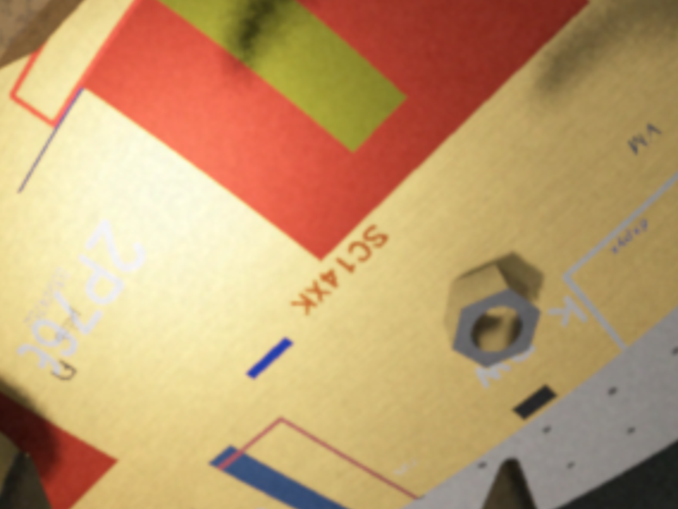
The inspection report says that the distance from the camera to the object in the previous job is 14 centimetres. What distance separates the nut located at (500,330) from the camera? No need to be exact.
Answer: Roughly 22 centimetres
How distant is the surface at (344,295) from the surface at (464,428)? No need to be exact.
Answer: Roughly 10 centimetres
